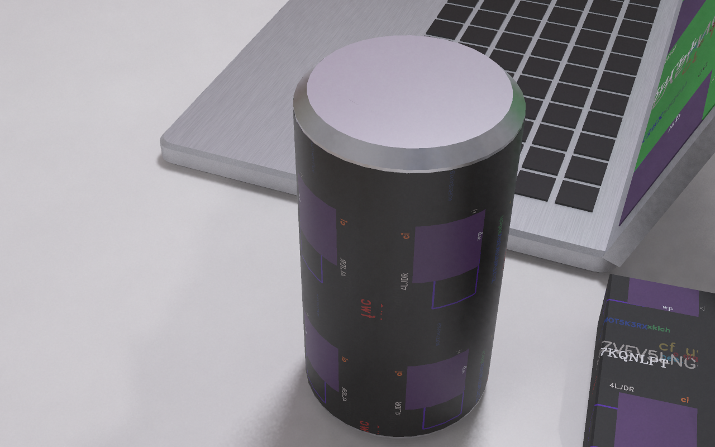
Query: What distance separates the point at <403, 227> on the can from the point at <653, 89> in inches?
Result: 10.1
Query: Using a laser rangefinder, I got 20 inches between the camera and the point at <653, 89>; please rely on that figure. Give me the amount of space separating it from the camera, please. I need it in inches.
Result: 20
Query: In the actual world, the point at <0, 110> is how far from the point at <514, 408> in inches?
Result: 12.7
